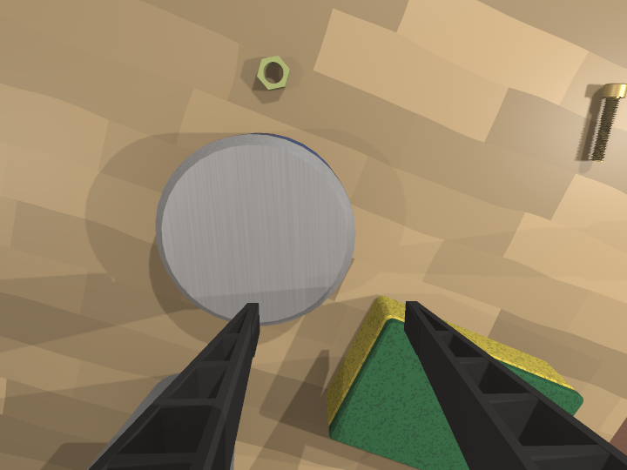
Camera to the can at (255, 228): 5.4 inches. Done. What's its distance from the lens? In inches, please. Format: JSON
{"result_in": 5.4}
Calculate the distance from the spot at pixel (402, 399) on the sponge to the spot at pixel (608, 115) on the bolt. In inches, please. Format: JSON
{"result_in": 5.6}
